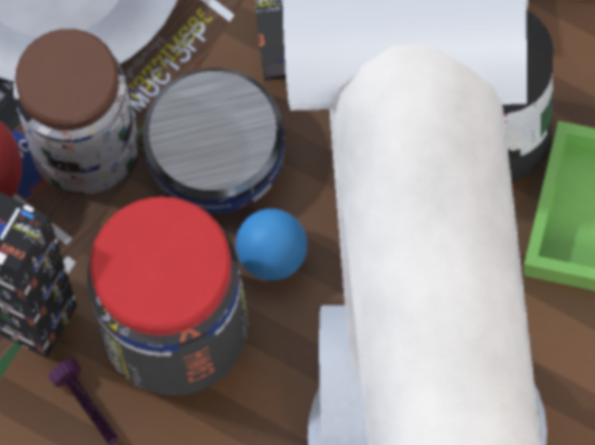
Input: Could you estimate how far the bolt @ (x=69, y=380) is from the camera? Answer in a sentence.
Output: The bolt @ (x=69, y=380) is at a depth of 2.48 metres.
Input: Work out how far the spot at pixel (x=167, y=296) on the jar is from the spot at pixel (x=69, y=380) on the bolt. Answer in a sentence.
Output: Measured point to point, the spot at pixel (x=167, y=296) on the jar and the spot at pixel (x=69, y=380) on the bolt are 0.13 metres apart.
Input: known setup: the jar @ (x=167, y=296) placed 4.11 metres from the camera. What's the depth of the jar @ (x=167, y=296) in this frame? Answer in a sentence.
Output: The distance from the camera to the jar @ (x=167, y=296) is 4.11 metres.
